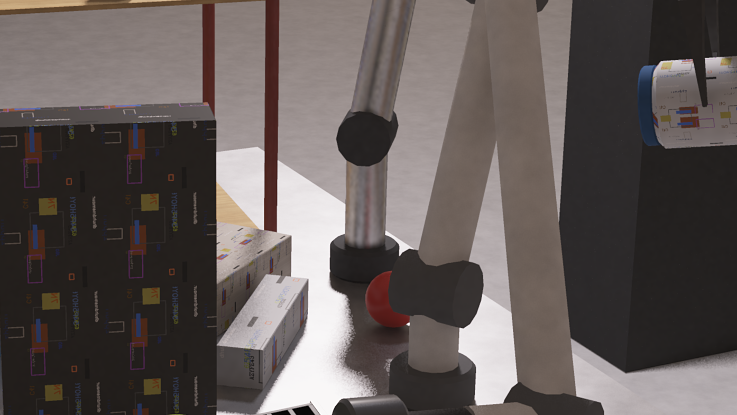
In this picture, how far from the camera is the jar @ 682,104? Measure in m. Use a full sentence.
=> The camera is separated from the jar @ 682,104 by 1.91 m.
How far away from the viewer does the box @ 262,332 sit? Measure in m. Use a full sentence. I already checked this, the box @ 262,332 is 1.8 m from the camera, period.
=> The box @ 262,332 has a depth from the camera of 1.8 m.
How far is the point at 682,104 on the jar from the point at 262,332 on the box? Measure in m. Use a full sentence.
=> Measured point to point, the point at 682,104 on the jar and the point at 262,332 on the box are 0.49 m apart.
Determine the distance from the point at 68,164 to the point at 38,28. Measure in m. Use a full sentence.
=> The direct distance between the point at 68,164 and the point at 38,28 works out to 4.98 m.
